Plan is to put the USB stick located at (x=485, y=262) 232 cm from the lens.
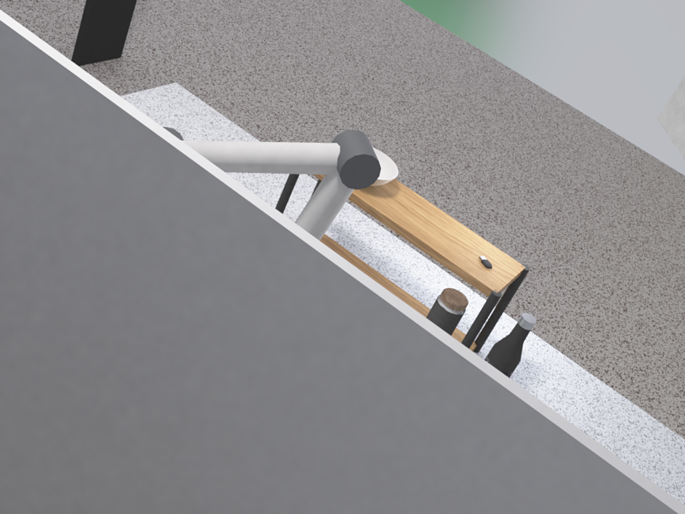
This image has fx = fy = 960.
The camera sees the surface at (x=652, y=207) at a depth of 525.2 cm.
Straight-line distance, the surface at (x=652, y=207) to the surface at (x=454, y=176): 132.4 cm.
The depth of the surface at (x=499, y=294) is 184.8 cm.
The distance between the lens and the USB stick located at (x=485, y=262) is 191.2 cm.
